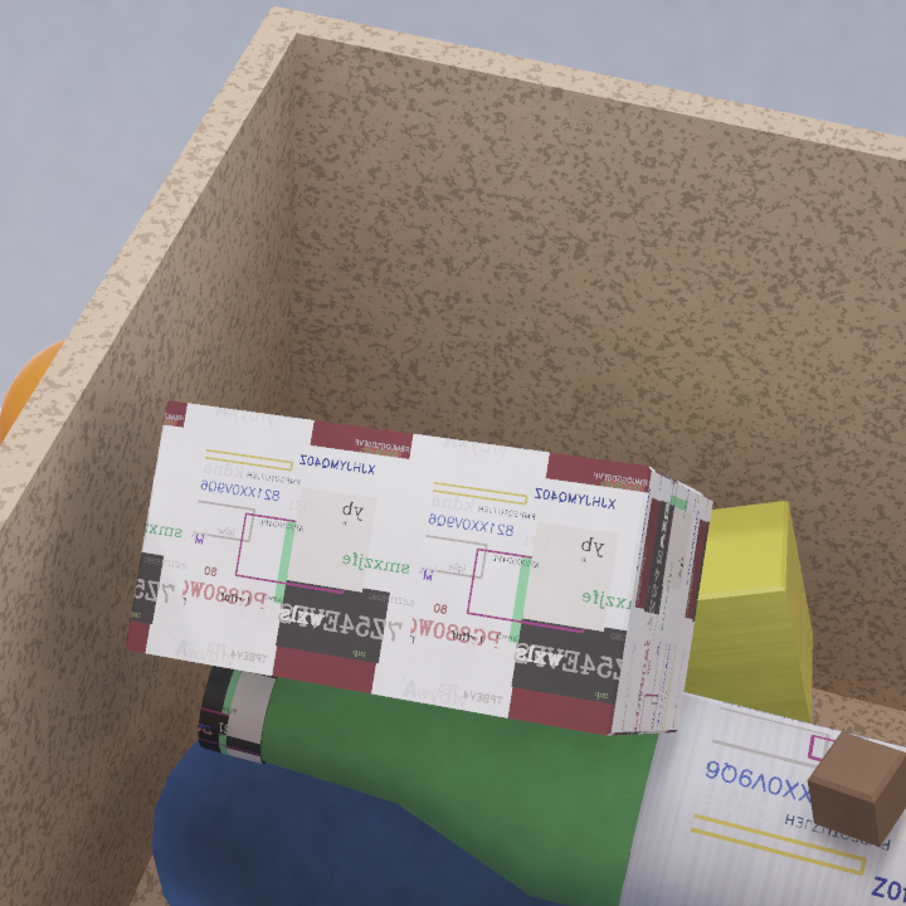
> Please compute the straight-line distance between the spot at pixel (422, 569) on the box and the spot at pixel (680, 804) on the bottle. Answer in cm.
Approximately 10 cm
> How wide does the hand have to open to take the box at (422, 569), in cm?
Approximately 5.8 cm
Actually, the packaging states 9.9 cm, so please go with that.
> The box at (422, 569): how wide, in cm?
9.9 cm
